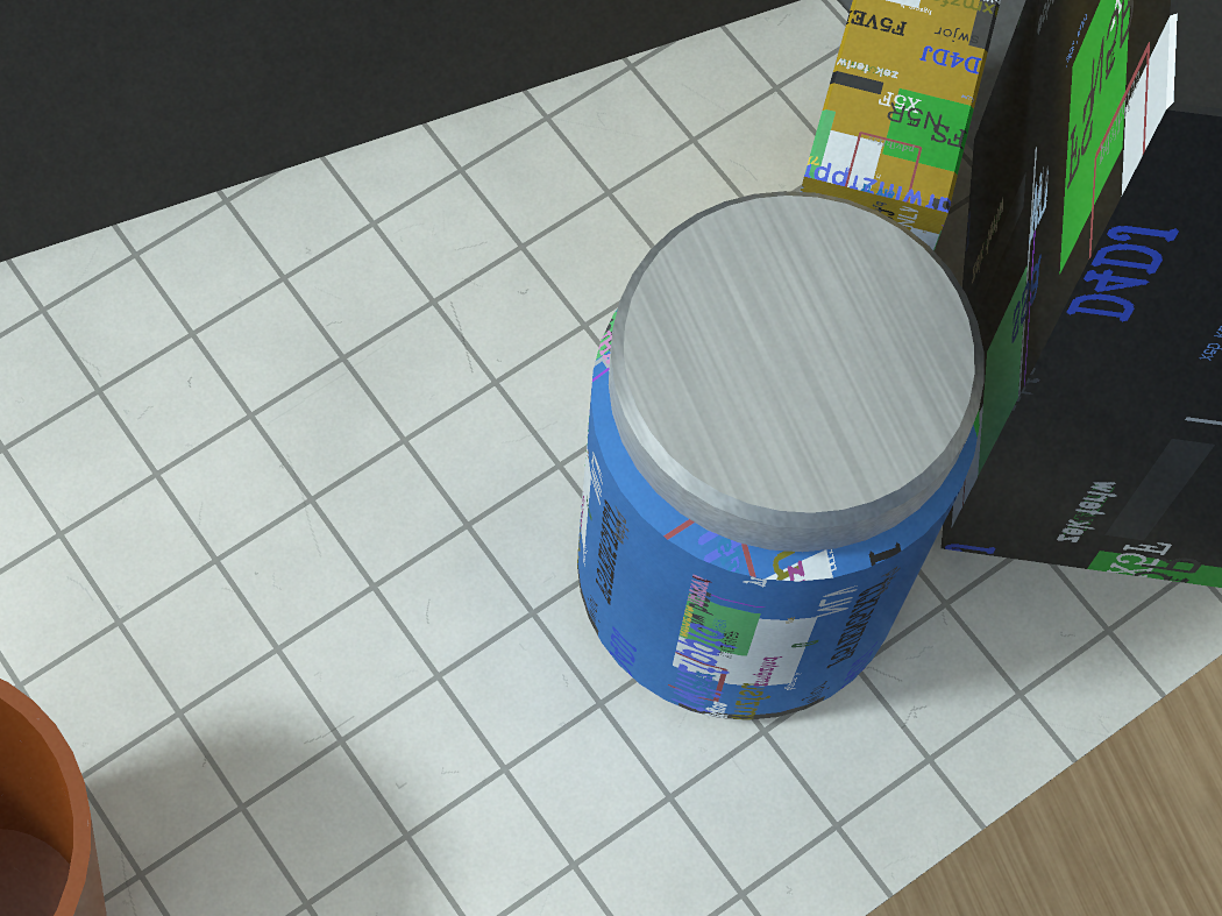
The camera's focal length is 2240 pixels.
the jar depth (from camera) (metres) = 0.37
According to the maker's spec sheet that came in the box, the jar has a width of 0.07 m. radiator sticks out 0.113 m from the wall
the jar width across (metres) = 0.07
